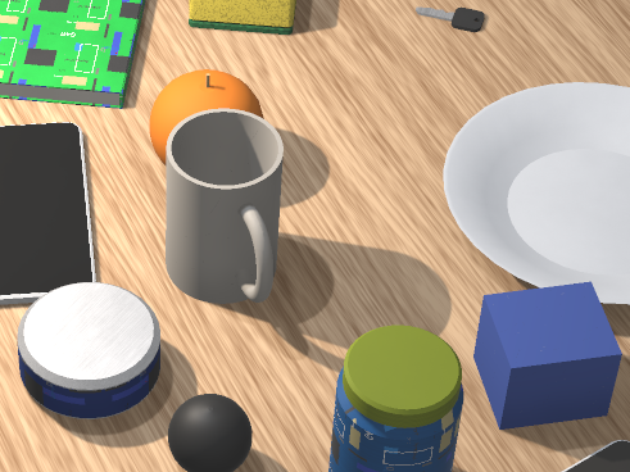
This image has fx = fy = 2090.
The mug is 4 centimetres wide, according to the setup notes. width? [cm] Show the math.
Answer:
Real size = 4.0 cm (your figure)
There's nothing to calculate: the width is 4.0 cm.
